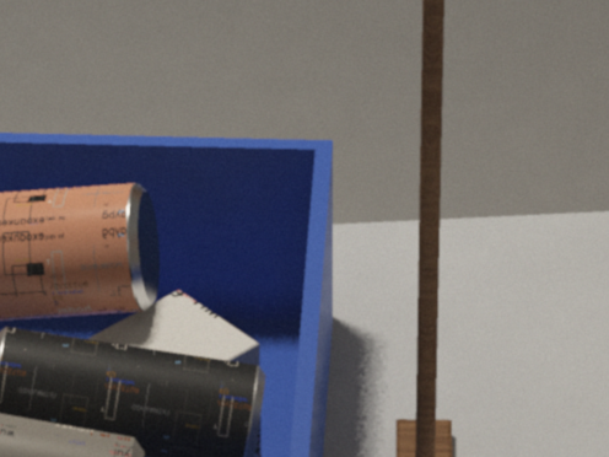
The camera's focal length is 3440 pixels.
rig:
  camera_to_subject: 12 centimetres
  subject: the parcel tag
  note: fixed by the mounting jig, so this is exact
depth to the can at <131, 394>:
167 centimetres
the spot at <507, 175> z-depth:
334 centimetres
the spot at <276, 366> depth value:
191 centimetres
